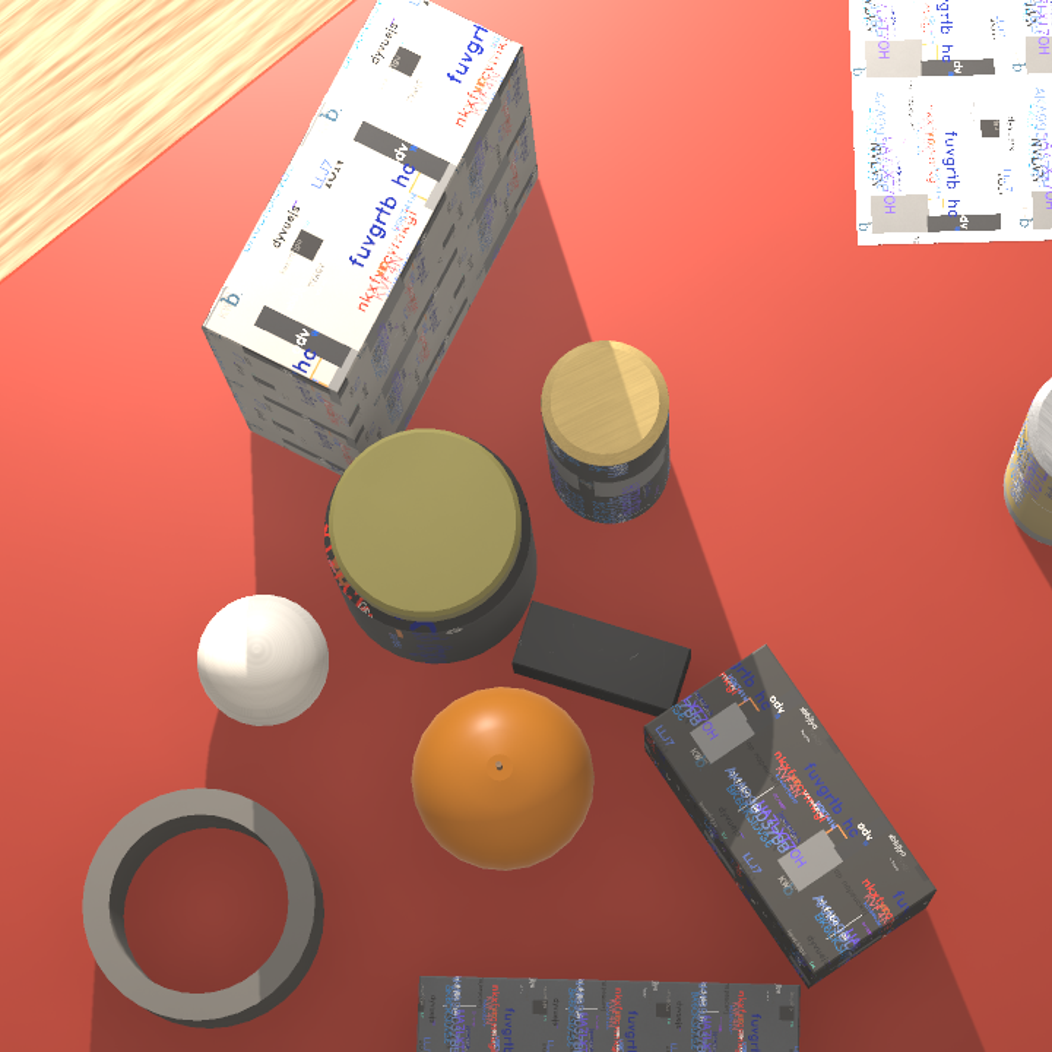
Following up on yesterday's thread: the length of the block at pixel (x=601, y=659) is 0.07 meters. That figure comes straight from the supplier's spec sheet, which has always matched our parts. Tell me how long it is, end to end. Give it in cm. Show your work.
Real span = 7.0 cm (from the question)
Answer: 7.0 cm
